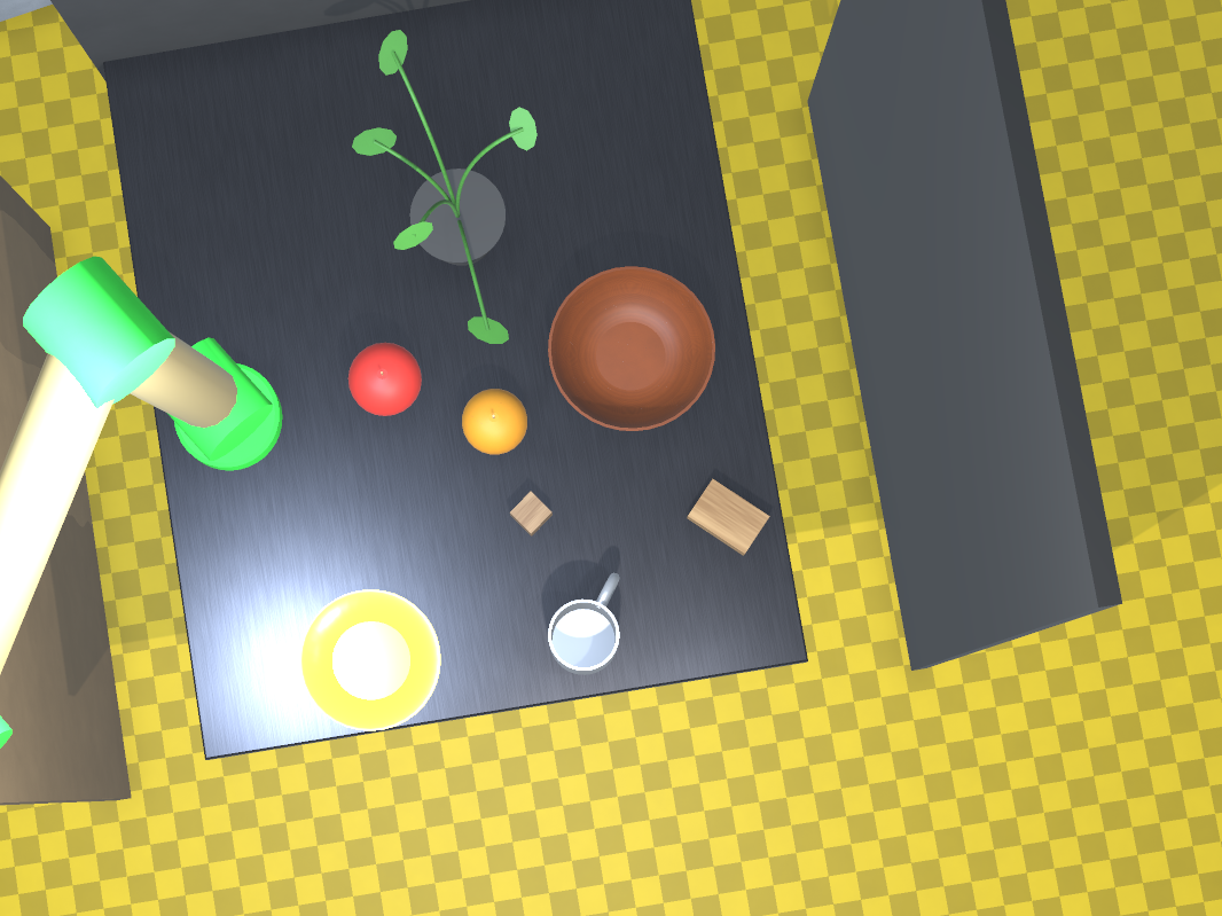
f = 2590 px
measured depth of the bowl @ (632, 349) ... 8.7 ft.
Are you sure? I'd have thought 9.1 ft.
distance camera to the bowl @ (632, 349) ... 8.7 ft.
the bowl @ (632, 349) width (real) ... 0.5 ft.
